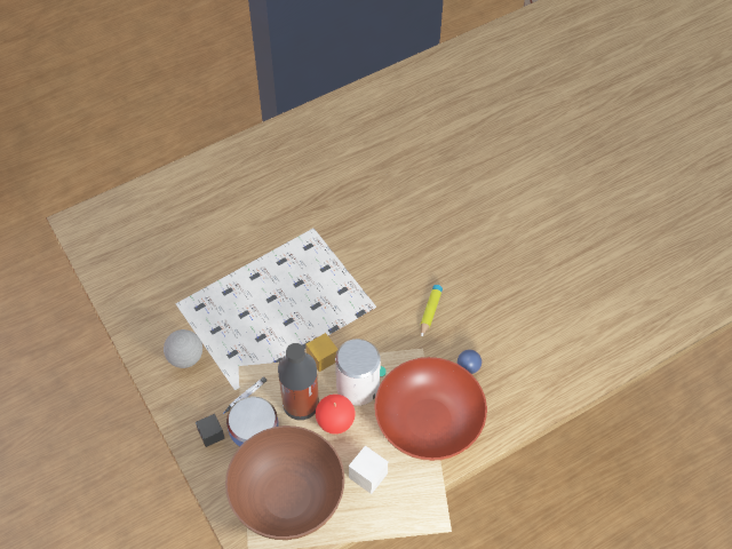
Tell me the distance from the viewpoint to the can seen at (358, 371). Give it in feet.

About 5.8 ft.

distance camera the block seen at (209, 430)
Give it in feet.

About 5.9 ft.

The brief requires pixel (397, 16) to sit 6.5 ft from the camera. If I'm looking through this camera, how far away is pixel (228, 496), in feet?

About 5.6 ft.

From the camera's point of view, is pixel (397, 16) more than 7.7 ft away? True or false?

True.

